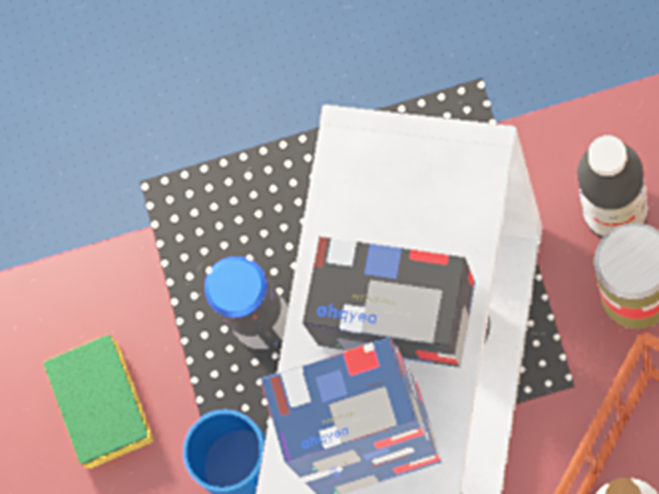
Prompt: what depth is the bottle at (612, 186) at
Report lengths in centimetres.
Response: 207cm.

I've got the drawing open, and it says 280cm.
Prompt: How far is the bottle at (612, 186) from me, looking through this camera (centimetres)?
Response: 280cm.

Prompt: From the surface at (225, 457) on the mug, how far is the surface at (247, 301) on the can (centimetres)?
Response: 24cm.

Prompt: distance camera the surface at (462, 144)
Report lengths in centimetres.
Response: 263cm.

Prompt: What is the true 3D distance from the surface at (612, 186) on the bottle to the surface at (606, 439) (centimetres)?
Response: 32cm.

